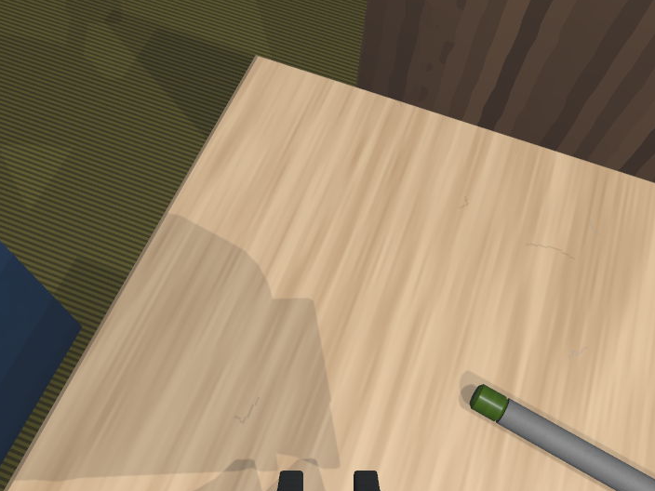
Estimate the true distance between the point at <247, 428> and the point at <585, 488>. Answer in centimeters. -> 9.9 centimetres
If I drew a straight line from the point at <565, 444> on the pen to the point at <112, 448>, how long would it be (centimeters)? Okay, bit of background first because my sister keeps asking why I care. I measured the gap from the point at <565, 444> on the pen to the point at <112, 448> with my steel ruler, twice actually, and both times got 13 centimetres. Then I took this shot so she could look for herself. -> 13 centimetres
